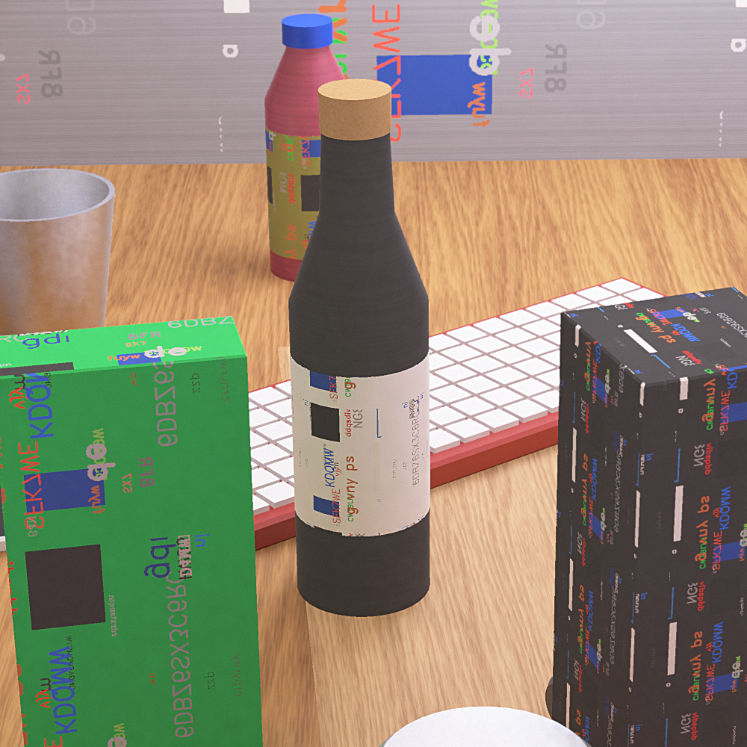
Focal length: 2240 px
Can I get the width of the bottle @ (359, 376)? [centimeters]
5.9 cm
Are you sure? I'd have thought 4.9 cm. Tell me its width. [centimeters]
5.9 cm
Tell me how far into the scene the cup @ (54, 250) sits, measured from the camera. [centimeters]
118.2 cm
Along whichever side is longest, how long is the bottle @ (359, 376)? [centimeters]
23.5 cm
